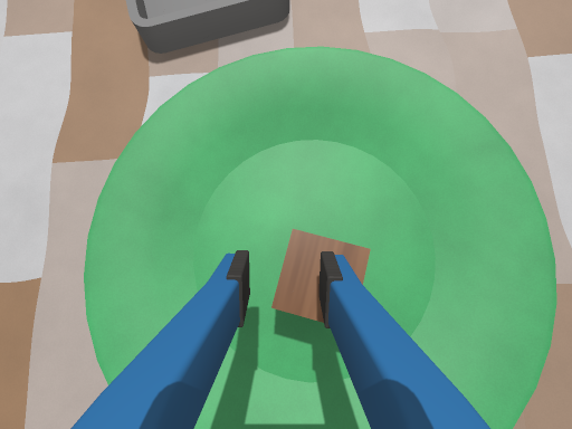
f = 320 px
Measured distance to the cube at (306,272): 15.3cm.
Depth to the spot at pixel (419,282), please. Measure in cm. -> The depth of the spot at pixel (419,282) is 18.9cm.
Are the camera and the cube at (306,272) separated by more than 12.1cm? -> yes
